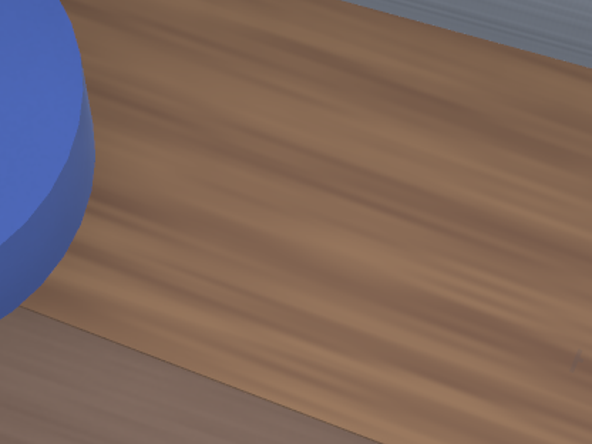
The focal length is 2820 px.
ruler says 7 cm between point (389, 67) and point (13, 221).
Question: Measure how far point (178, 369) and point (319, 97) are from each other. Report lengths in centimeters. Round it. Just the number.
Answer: 5

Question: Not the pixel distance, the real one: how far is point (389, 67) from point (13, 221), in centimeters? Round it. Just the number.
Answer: 7

